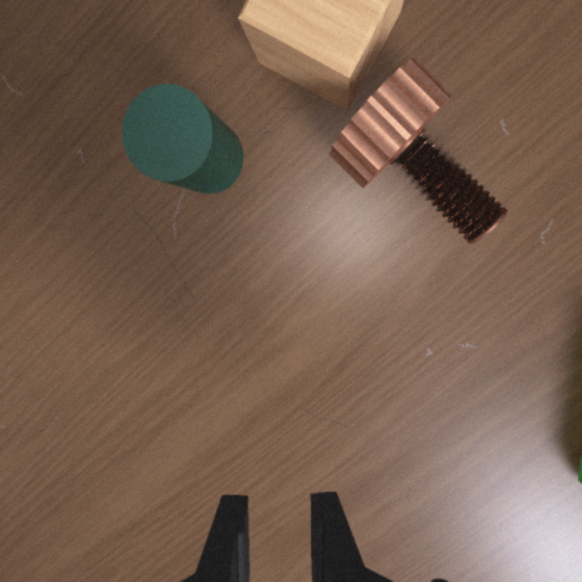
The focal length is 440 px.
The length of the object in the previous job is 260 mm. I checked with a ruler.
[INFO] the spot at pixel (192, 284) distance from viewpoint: 176 mm
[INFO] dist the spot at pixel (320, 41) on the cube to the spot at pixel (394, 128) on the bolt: 32 mm
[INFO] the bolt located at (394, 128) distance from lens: 125 mm
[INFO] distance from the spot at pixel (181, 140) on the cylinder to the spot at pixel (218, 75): 52 mm
